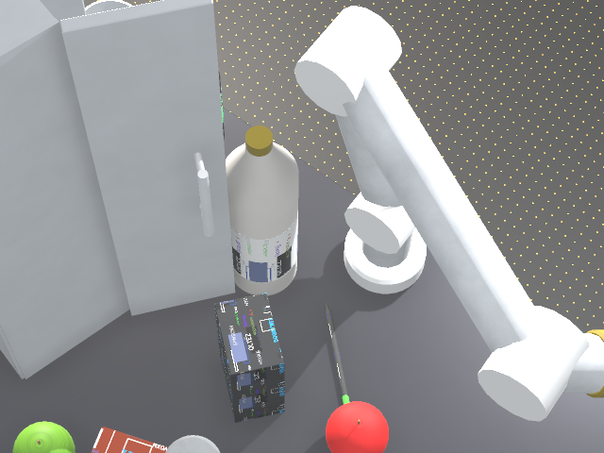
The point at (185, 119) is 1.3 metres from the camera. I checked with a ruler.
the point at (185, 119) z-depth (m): 1.3
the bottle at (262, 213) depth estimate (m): 1.48
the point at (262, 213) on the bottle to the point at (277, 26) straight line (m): 1.28
